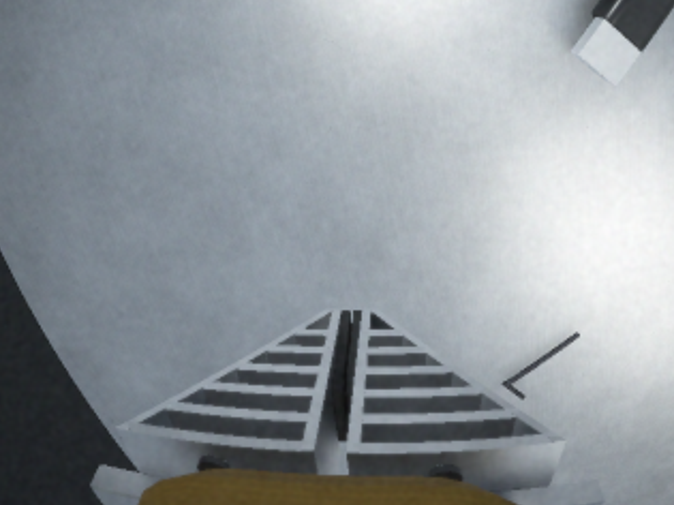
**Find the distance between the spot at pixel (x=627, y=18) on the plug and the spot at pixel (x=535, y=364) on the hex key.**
Approximately 18.5 centimeters

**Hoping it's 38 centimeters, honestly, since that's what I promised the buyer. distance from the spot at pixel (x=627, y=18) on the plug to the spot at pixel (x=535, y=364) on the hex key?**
Approximately 18.5 centimeters

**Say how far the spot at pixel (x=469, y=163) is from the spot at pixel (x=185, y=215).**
Approximately 13 centimeters

